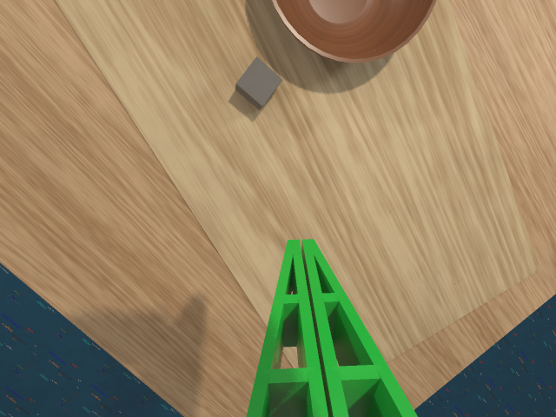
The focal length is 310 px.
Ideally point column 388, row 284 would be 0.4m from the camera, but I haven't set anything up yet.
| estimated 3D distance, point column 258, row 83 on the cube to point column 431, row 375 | 0.4m. |
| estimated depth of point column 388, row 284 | 0.35m. |
